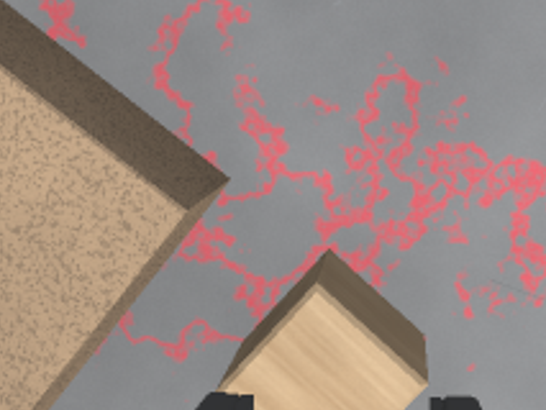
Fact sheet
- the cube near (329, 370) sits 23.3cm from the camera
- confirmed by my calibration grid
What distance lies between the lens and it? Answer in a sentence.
The depth at the cube near (329, 370) is 23.3cm.
